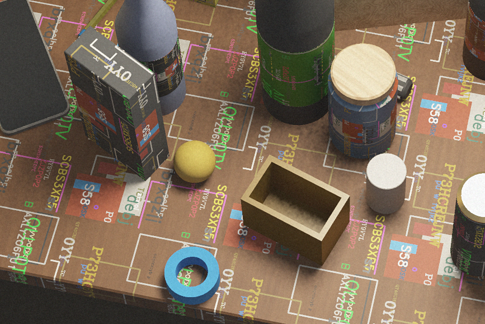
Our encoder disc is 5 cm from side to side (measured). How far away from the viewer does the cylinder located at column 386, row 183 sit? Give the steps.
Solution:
Real size ≈ 3.8 cm
Edges: (366, 182), (405, 184)
Apparent size = √((405 − 366)² + (184 − 182)²) = 39 px
Focal length ≈ 1920 px
Distance from the camera = focal length × real size ÷ apparent size = 1920 × 3.8 ÷ 39 = 187.1 cm
